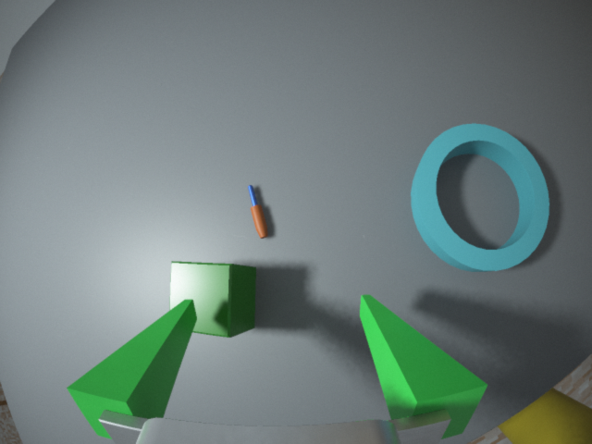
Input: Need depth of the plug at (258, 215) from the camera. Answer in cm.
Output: 21.9 cm.
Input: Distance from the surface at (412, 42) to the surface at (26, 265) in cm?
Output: 52.8 cm.
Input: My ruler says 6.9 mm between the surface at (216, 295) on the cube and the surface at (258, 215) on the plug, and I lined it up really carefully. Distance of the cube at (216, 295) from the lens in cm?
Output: 17.5 cm.
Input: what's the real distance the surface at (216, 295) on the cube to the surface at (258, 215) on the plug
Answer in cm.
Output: Roughly 6.9 cm. The 6.9 mm figure must have the wrong number or unit.
